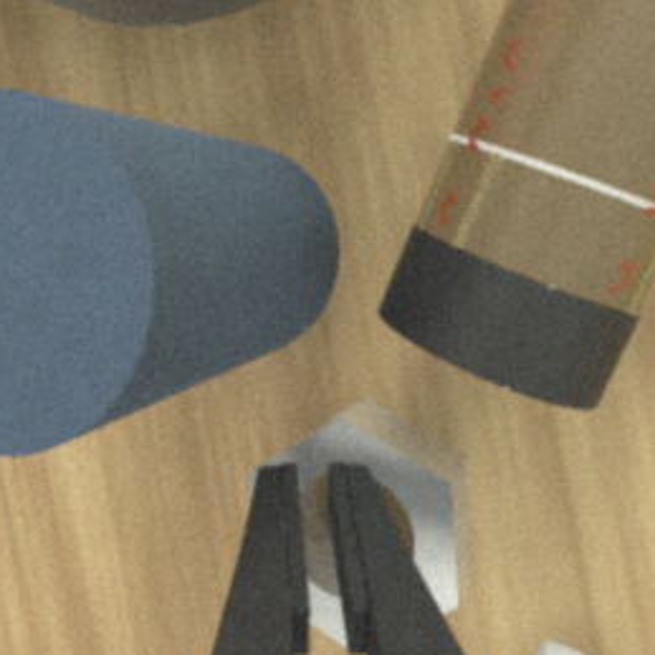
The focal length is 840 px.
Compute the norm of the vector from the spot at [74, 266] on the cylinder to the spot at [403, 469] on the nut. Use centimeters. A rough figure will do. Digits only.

7

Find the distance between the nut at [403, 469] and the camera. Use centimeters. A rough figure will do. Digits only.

13

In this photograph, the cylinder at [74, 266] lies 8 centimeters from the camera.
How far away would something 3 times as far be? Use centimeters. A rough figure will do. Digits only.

24

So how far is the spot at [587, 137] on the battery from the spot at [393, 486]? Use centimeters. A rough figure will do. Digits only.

6

